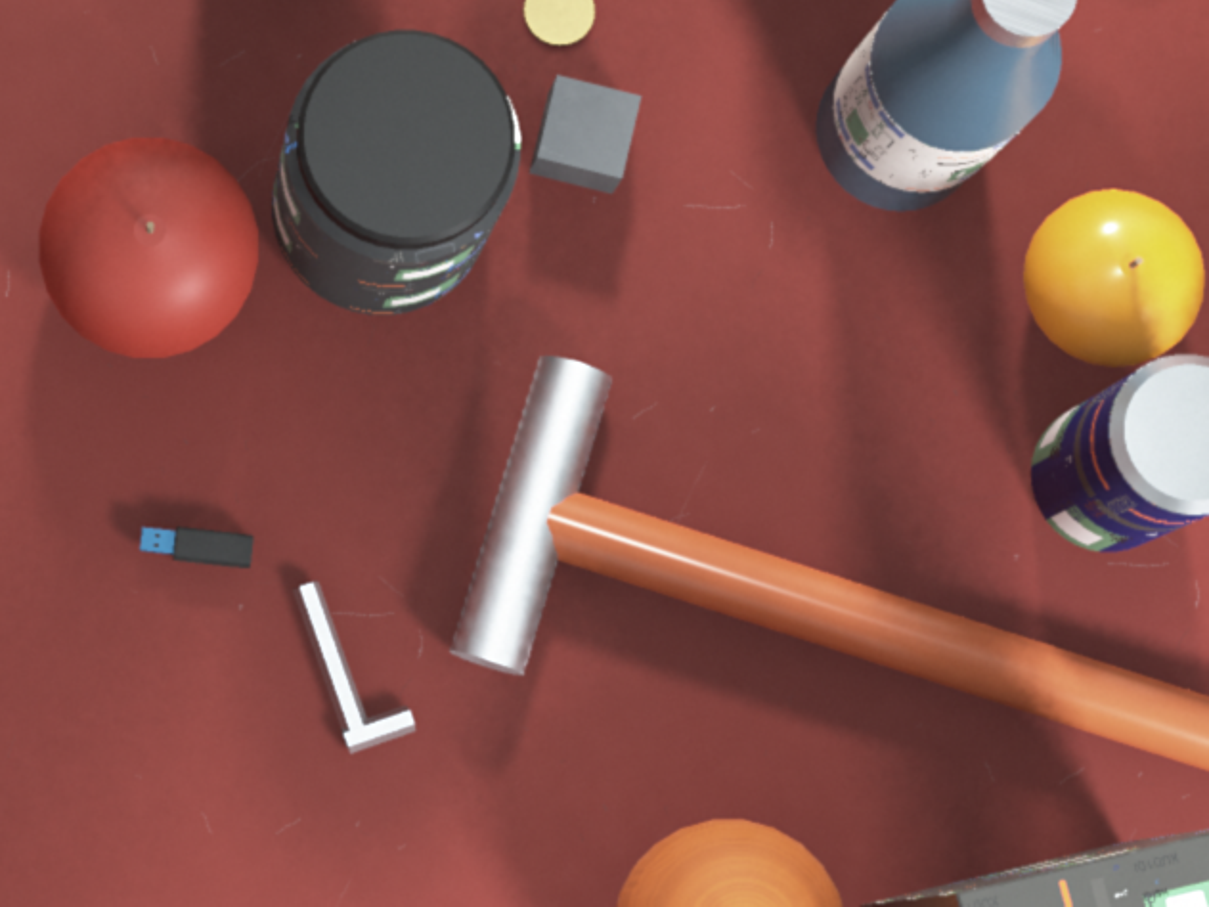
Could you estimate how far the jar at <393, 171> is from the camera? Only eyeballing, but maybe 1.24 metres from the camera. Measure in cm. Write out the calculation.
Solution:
True size ≈ 7.6 cm
Edges: (289, 120), (495, 223)
Apparent size = √((495 − 289)² + (223 − 120)²) = 230 px
Focal length ≈ 4460 px
Distance = focal length × true size / apparent size = 4460 × 7.6 / 230 = 147.4 cm
